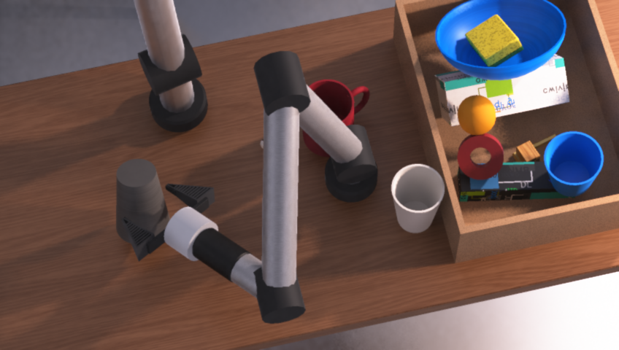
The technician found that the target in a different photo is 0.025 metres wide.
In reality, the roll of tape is 0.07 metres wide.
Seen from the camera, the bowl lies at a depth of 2.37 metres.
